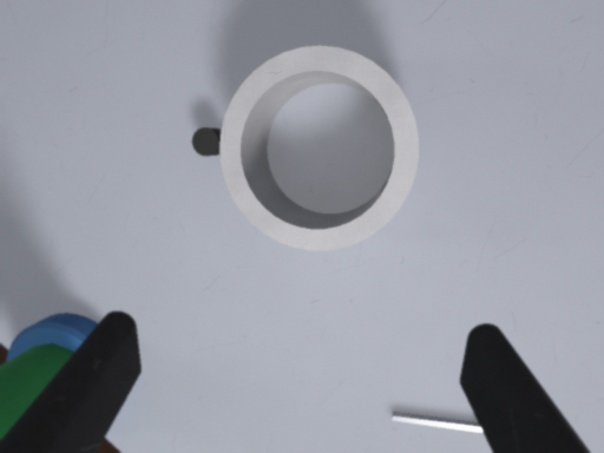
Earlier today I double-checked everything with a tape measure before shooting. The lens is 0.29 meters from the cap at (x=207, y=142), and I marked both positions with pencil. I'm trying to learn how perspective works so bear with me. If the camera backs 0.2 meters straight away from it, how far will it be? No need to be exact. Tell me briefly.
Going by the figure you gave, it's 0.49 meters.

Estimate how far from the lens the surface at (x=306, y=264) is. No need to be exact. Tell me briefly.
The camera is separated from the surface at (x=306, y=264) by 0.31 meters.

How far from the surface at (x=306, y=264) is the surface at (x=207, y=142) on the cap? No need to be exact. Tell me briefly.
Straight-line distance, the surface at (x=207, y=142) on the cap to the surface at (x=306, y=264): 0.11 meters.

